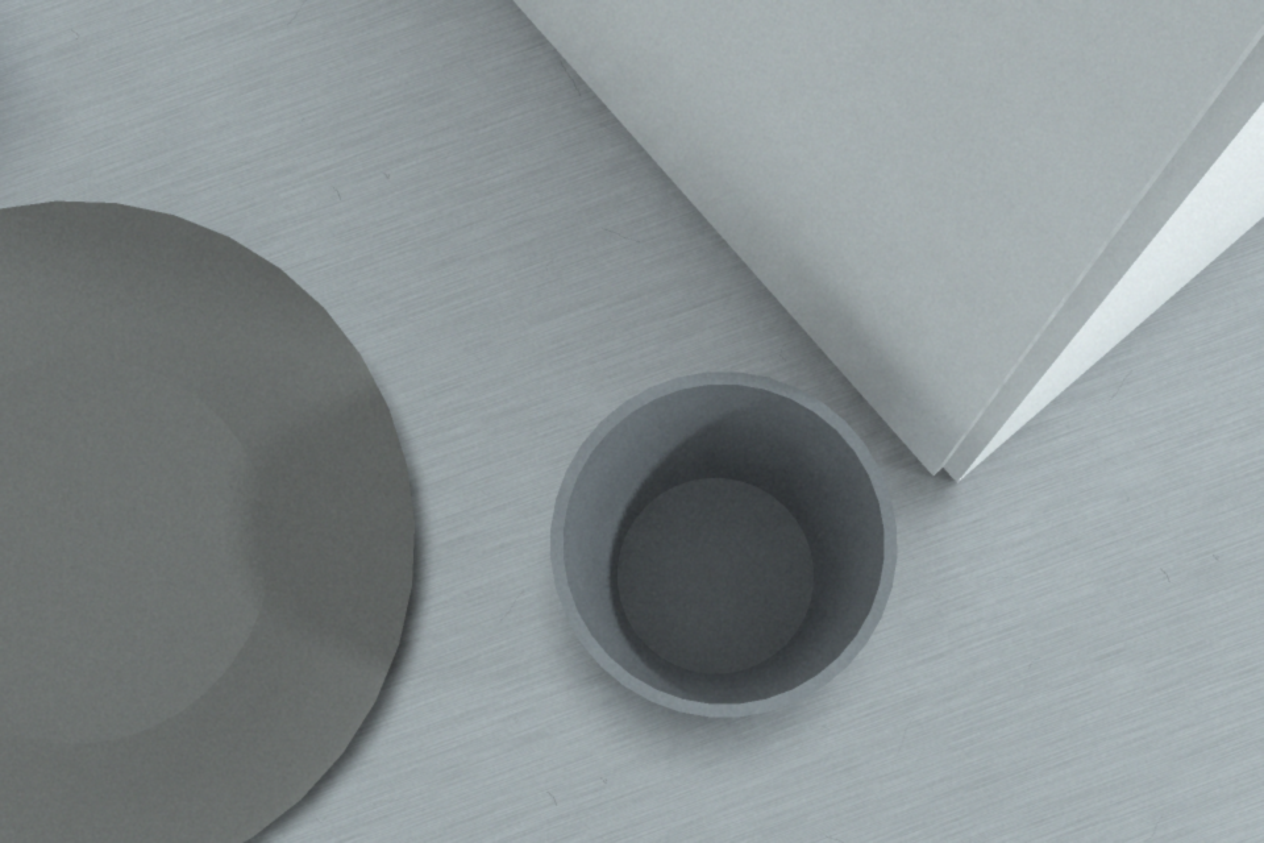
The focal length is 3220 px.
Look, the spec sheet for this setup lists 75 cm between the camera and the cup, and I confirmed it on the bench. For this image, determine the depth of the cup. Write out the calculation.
Distance ≈ 75.0 cm (given)
There's nothing to calculate: the depth is 75.0 cm.
